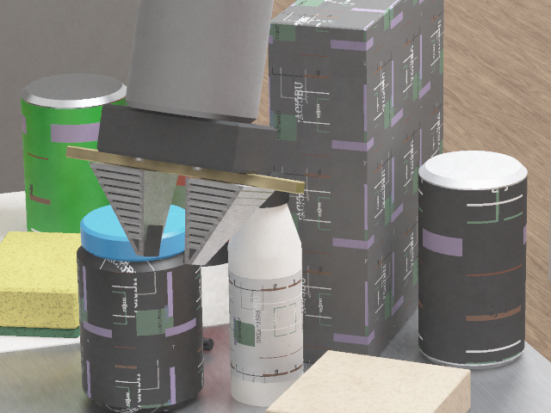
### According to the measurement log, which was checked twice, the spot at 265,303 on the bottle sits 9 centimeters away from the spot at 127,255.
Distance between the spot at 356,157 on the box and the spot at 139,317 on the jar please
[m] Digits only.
0.17

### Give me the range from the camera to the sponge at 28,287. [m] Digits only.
1.75

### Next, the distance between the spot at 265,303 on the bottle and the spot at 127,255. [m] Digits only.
0.09

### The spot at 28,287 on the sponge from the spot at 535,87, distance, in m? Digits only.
3.74

